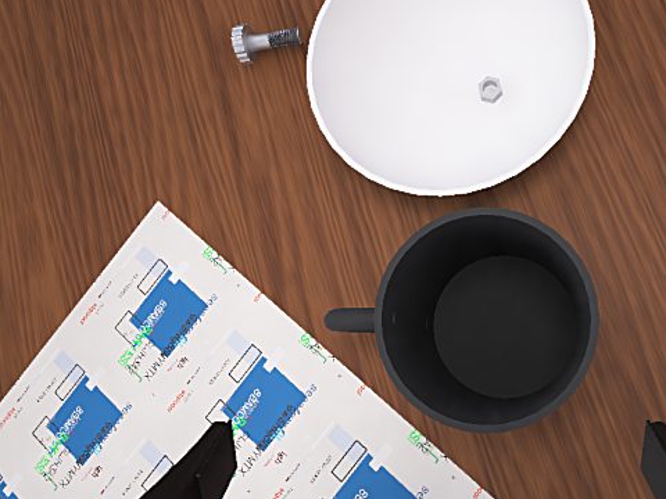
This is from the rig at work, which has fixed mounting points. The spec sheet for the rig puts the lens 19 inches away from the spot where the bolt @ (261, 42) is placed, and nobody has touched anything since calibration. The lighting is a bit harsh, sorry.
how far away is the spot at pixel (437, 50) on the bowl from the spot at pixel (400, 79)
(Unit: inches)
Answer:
1.4 inches
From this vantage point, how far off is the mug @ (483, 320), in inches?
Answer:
The camera is 15.8 inches from the mug @ (483, 320).
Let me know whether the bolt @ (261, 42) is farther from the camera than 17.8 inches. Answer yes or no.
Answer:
yes
